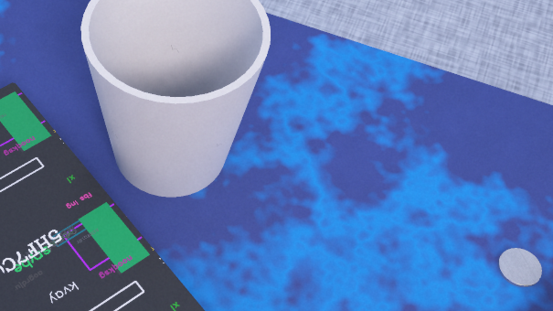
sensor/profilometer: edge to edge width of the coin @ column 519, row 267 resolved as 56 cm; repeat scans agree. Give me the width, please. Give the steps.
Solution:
56 cm can't be right, so I'll go by the picture.
Depth ≈ 37.9 cm
Edges: (504, 251), (535, 283)
Apparent size = √((535 − 504)² + (283 − 251)²) = 45 px
Focal length ≈ 890 px
Real size = depth × apparent size / focal length = 37.9 × 45 / 890 = 1.9 cm
